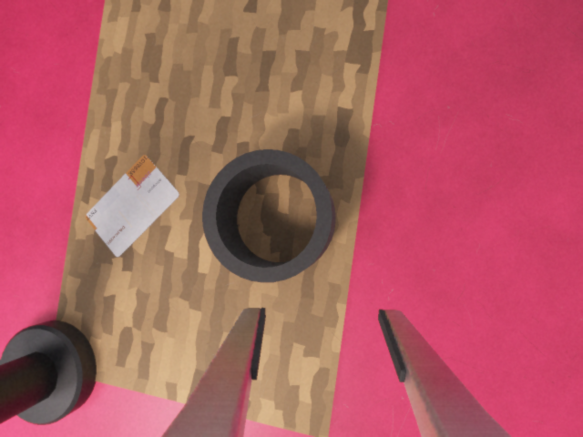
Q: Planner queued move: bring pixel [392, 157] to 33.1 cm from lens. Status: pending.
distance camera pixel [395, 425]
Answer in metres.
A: Estimated at 0.278 m.
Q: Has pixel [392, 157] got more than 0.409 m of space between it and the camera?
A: Nope.
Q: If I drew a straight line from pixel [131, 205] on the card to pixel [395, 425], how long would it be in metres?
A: 0.298 m
